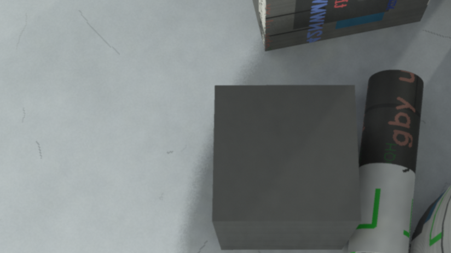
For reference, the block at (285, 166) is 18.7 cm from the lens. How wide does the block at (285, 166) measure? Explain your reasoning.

Depth = 18.7 cm, as given
Endpoints: (213, 167), (358, 167)
Size in pixels = 358 - 213 = 145 px
Focal length ≈ 600 px
Physical size = depth · size in pixels / focal length = 18.7 · 145 / 600 = 4.5 cm
